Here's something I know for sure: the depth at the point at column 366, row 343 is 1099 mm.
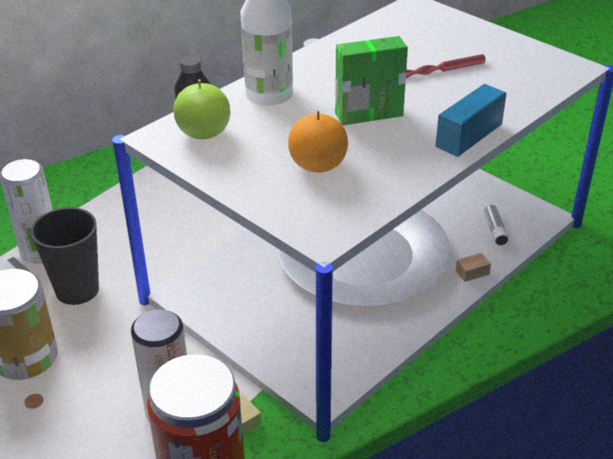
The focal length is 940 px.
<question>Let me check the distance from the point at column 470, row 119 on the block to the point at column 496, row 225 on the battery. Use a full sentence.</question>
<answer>A straight line from the point at column 470, row 119 on the block to the point at column 496, row 225 on the battery would be 295 mm long.</answer>
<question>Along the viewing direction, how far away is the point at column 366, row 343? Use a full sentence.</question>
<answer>Along the camera's viewing axis, the point at column 366, row 343 is 1099 mm out.</answer>
